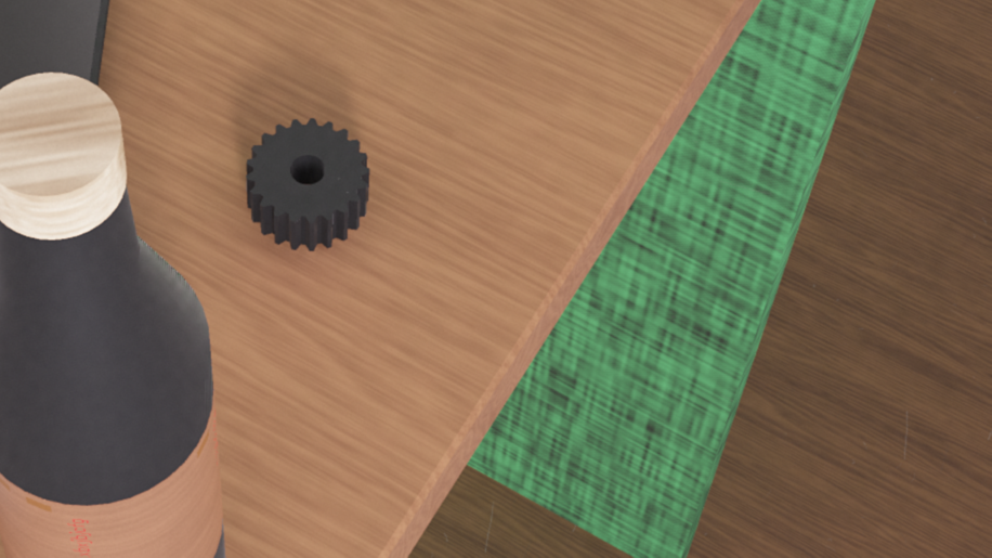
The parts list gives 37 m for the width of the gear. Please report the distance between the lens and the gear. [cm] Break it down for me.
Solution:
37 m can't be right, so I'll go by the picture.
True span ≈ 3.7 cm
Endpoints: (247, 184), (368, 184)
Span in the image = 368 - 247 = 121 px
Focal length ≈ 2350 px
Distance from the camera = focal length × true span / span in the image = 2350 × 3.7 / 121 = 71.9 cm
